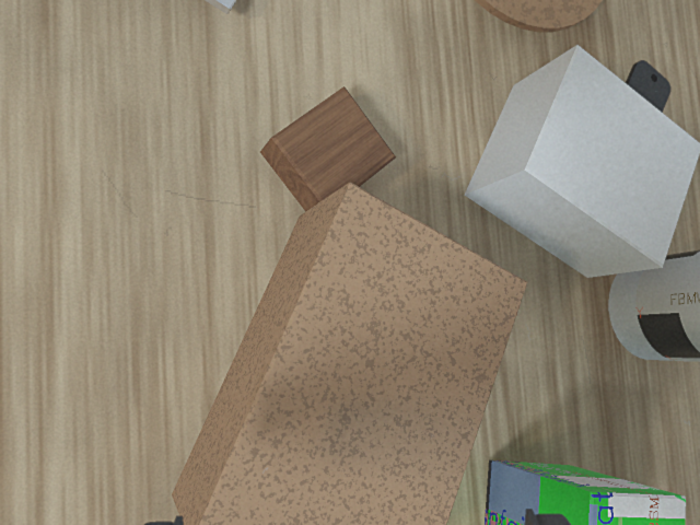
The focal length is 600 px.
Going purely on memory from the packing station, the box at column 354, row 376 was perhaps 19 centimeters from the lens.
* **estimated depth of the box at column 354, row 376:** 16.3 centimeters.
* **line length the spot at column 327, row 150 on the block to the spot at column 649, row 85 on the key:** 17.6 centimeters.
